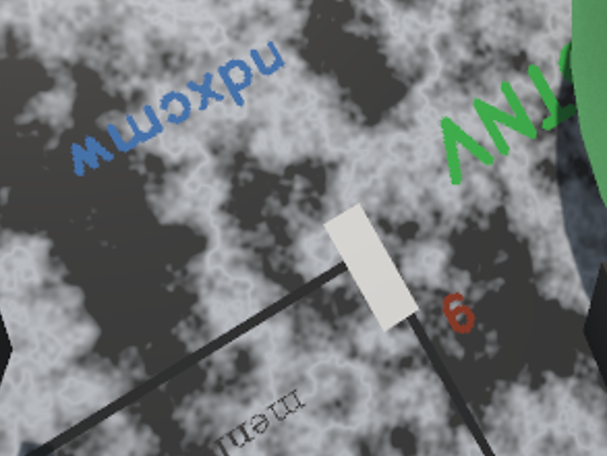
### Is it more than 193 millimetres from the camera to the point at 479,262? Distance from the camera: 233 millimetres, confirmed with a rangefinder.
yes

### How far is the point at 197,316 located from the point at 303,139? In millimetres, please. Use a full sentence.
The Euclidean distance from the point at 197,316 to the point at 303,139 measures 57 millimetres.

